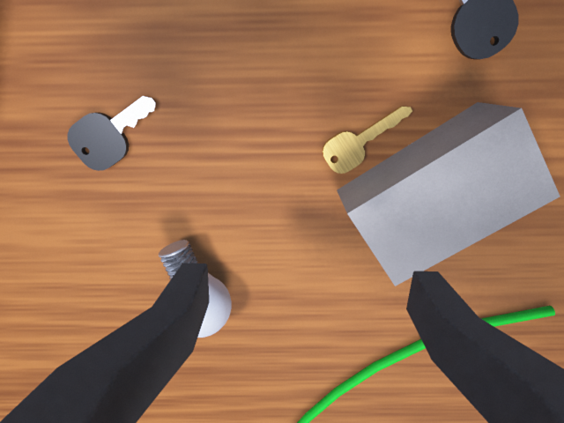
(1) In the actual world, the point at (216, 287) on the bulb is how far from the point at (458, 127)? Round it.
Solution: 0.14 meters
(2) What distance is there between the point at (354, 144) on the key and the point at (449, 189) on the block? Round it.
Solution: 0.05 meters
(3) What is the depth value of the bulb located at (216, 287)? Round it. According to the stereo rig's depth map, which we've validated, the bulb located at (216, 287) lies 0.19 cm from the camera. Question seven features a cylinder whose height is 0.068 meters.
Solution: Roughly 0.19 meters. The 0.19 cm figure must have the wrong number or unit.
